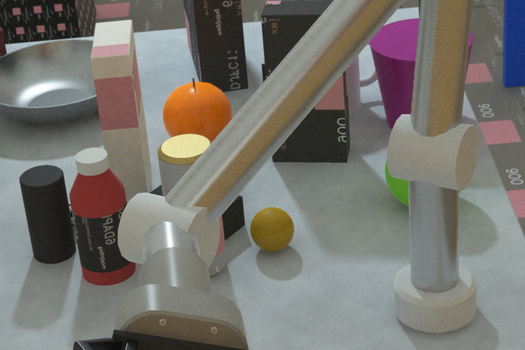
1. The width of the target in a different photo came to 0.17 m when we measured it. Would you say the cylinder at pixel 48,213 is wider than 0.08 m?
No
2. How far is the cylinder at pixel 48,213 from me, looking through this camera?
1.26 m
